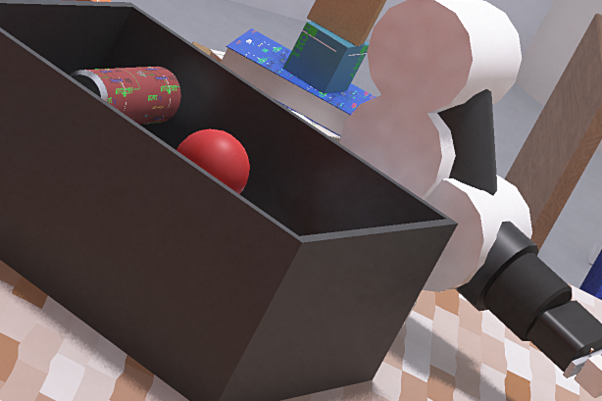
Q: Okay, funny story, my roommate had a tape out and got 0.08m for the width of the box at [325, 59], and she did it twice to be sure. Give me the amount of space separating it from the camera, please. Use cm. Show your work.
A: Physical size = 8.0 cm (from the question)
Edges: (296, 42), (355, 72)
Size in the image = √((355 - 296)² + (72 - 42)²) = 66 px
Focal length ≈ 2830 px
Distance from the camera = focal length · physical size / size in the image = 2830 · 8.0 / 66 = 343.0 cm
